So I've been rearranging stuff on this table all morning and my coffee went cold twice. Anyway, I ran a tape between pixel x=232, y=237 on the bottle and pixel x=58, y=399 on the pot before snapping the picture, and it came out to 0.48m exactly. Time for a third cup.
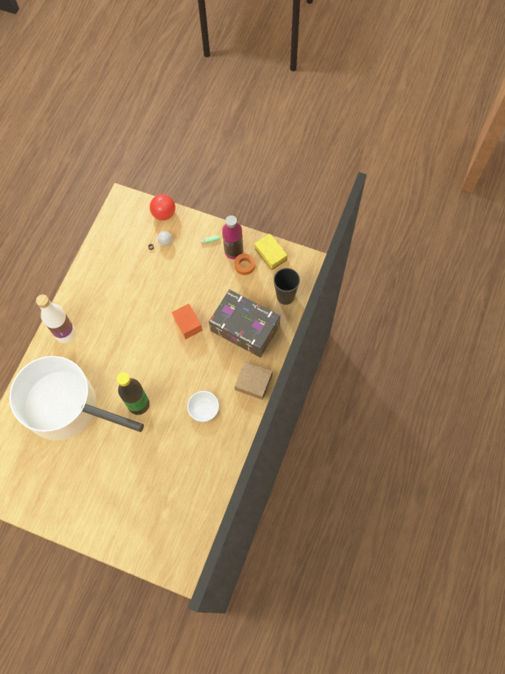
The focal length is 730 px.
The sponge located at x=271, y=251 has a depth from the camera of 1.56m.
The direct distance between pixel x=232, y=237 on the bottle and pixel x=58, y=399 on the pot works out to 0.48m.
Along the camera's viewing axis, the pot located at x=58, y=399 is 1.47m out.
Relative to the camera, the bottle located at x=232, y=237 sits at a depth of 1.49m.
